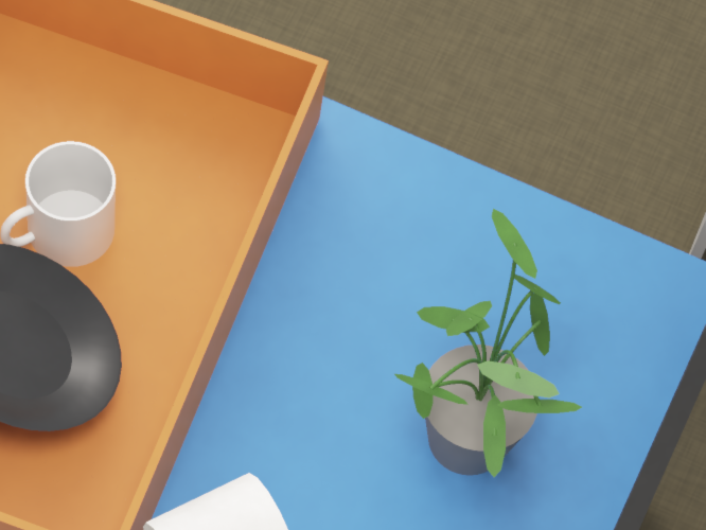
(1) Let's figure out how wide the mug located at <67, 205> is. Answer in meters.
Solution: roughly 0.1m
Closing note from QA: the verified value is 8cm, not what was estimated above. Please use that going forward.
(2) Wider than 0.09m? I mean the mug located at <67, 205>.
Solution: nope
